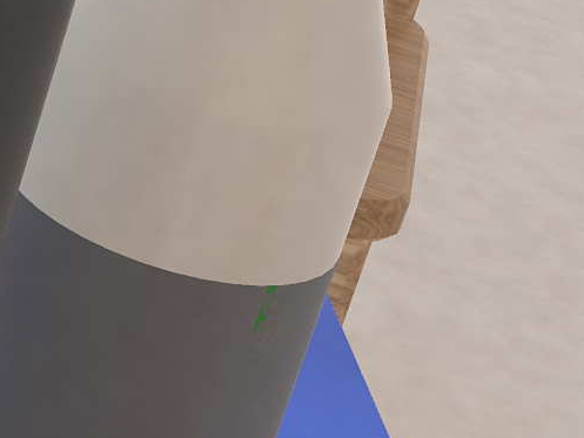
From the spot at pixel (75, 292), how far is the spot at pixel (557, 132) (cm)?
294.2
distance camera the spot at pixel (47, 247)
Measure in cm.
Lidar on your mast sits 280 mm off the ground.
59.4
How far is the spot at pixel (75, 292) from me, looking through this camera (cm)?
59.3
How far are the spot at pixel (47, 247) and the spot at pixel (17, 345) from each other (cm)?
2.4
